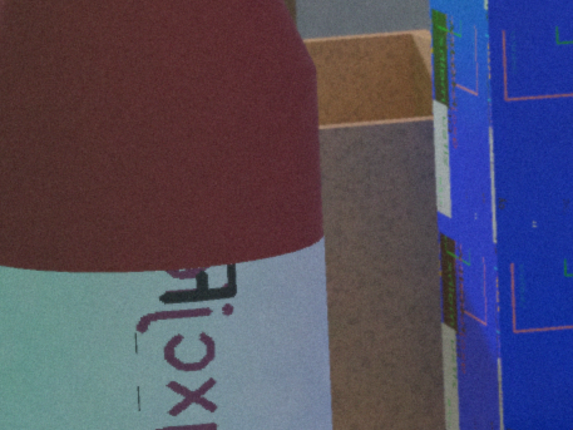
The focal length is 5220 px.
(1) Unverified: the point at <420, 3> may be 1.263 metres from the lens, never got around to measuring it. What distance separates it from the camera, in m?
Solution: approximately 5.971 metres
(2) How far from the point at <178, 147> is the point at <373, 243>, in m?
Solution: approximately 0.424 metres
